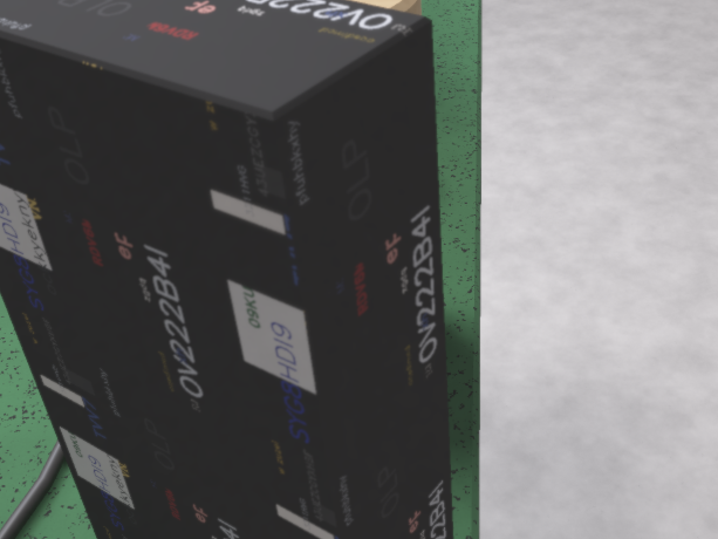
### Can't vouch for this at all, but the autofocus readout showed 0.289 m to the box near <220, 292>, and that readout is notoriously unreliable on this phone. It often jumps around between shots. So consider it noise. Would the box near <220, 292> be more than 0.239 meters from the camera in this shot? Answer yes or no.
No.

